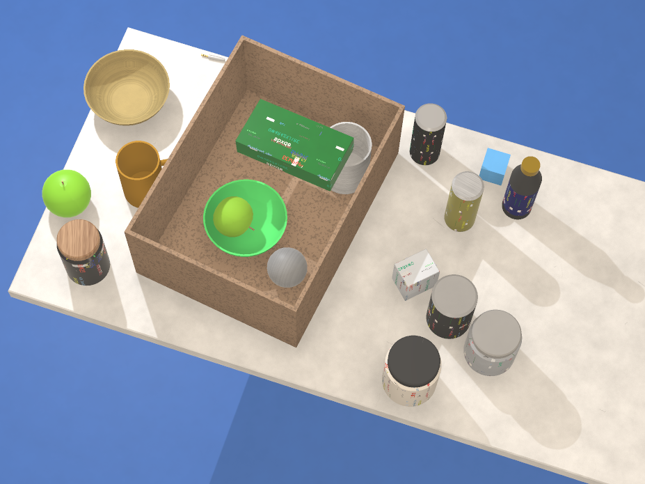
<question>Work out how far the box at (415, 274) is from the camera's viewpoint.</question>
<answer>roughly 2.23 meters</answer>
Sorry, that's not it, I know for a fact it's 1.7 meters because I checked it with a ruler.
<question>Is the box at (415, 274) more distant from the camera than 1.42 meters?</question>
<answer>yep</answer>
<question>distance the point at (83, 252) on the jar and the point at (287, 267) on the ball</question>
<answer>roughly 0.25 meters</answer>
